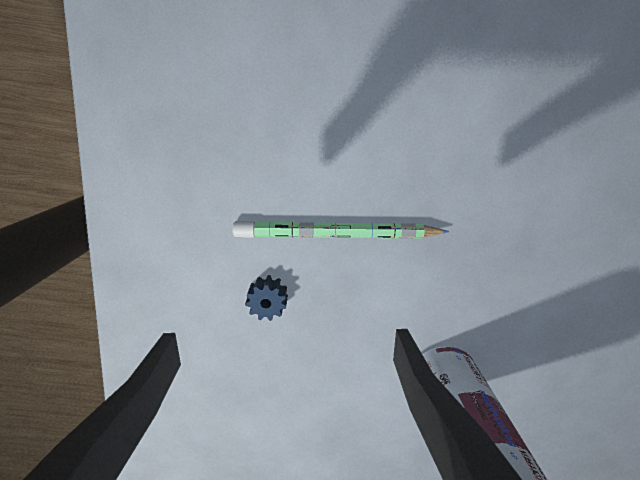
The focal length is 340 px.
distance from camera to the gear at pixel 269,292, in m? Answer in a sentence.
The camera sees the gear at pixel 269,292 at a depth of 0.234 m.
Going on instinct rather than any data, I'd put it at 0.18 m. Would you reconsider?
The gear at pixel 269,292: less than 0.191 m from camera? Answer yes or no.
No.
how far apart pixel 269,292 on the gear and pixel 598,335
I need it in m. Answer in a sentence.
A string stretched from pixel 269,292 on the gear to pixel 598,335 would measure 0.259 m.
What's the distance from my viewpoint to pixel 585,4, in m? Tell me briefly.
Pixel 585,4 is at a depth of 0.188 m.
